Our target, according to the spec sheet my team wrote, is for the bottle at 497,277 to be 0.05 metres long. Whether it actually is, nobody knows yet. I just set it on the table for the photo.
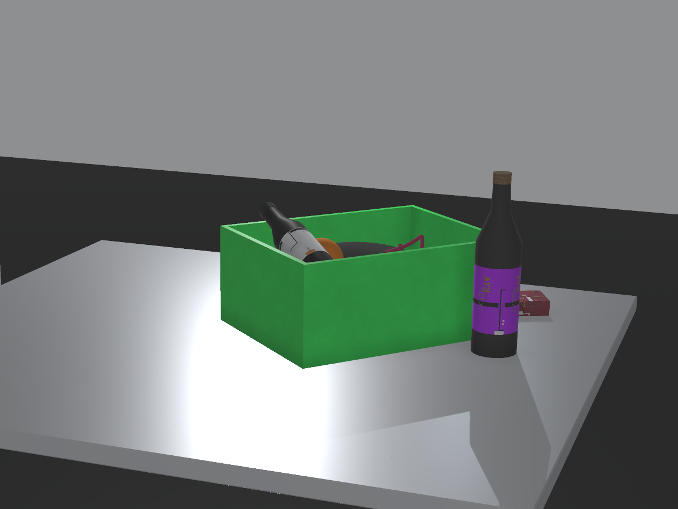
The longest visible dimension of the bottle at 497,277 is 0.31 metres.
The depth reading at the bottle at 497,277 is 2.21 metres.
